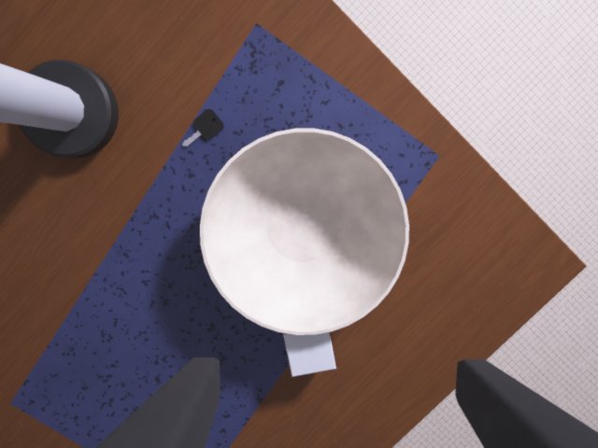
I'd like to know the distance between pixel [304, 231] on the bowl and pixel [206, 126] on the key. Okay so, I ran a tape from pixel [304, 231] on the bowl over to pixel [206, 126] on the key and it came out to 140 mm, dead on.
140 mm

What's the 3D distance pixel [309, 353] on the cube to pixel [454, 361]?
163 mm

